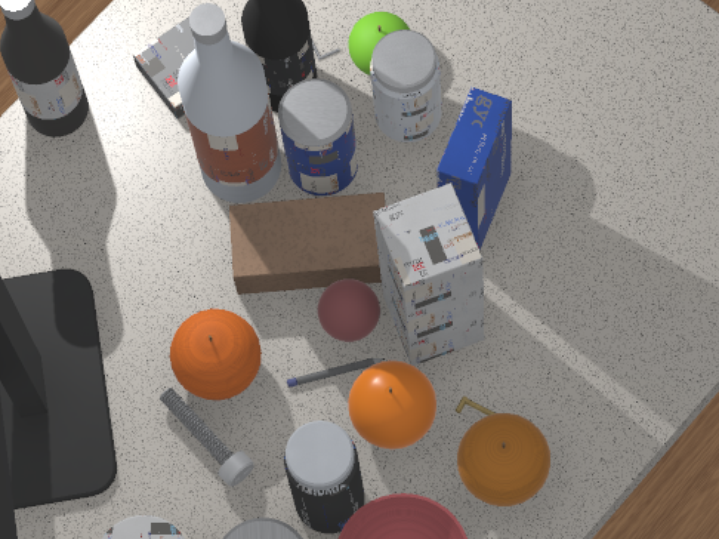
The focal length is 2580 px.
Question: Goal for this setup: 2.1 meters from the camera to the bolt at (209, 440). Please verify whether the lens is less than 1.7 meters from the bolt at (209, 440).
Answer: no

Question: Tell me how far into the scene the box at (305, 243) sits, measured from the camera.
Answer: That's 2.3 meters.

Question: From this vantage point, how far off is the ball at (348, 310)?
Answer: Maybe 2.3 meters.

